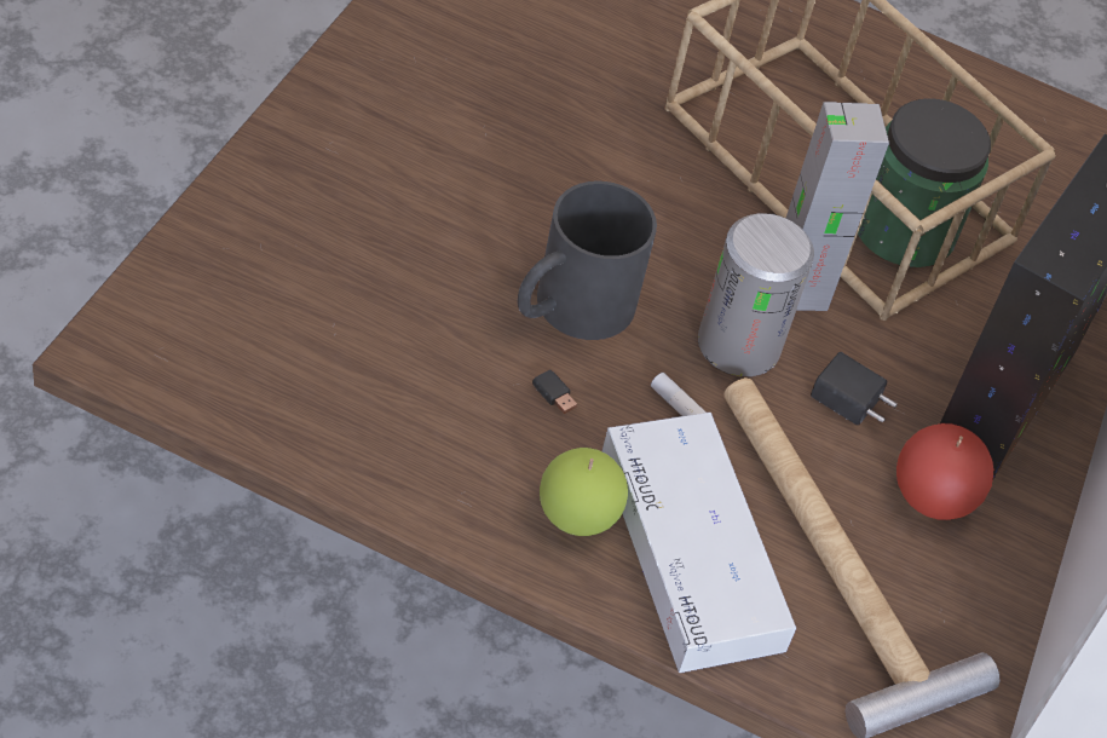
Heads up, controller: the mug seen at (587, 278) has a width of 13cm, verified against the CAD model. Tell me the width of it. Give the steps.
Actual size ≈ 13.0 cm (given)
There's nothing to calculate: the width is 13.0 cm.
